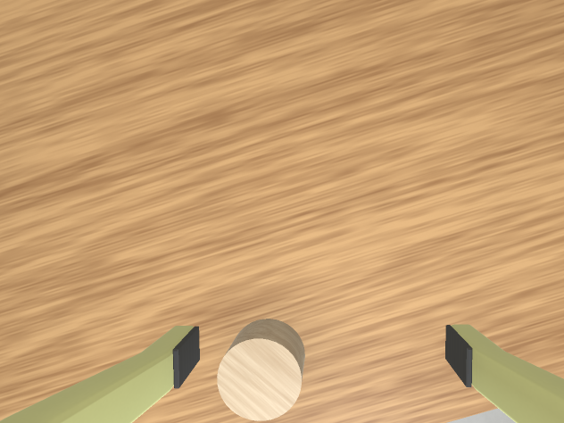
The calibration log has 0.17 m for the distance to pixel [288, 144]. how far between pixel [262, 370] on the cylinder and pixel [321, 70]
0.135 m

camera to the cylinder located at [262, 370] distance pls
0.153 m

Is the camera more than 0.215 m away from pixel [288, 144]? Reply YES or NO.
NO

